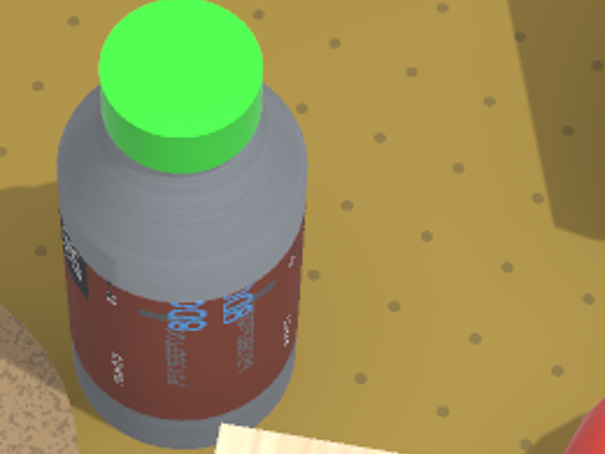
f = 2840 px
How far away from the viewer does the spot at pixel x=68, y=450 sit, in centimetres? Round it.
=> approx. 60 centimetres
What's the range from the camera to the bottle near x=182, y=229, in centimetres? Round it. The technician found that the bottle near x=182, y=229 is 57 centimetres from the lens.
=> 57 centimetres
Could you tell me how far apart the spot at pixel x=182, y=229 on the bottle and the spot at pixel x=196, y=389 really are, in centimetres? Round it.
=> approx. 7 centimetres
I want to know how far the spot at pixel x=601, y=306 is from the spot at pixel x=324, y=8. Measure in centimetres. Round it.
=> approx. 11 centimetres
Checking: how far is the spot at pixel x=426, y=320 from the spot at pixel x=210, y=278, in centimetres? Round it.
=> approx. 10 centimetres
